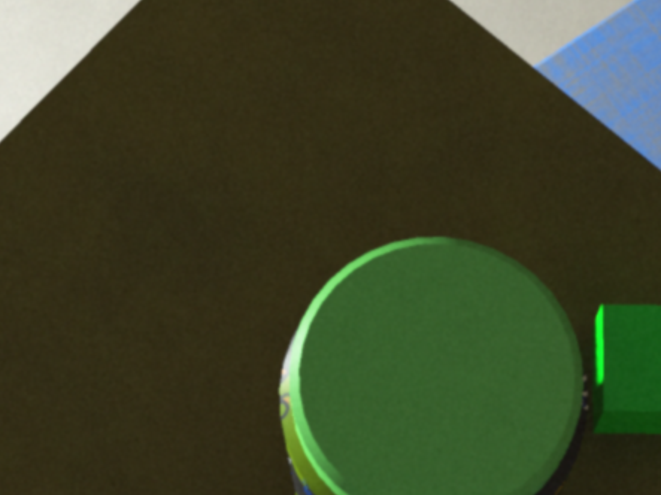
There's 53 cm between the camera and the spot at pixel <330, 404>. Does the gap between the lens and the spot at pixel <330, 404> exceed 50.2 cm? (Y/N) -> Y
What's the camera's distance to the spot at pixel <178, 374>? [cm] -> 66.3
